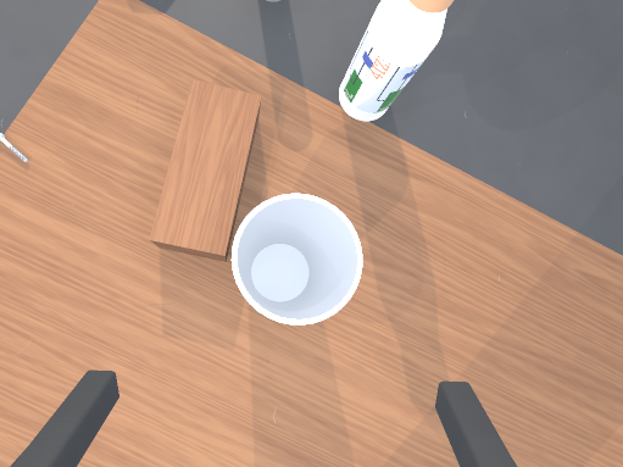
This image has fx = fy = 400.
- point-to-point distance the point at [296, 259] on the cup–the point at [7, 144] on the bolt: 0.226 metres
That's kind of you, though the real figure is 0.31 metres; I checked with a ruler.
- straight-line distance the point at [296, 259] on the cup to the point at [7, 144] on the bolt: 0.31 metres
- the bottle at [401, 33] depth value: 0.335 metres
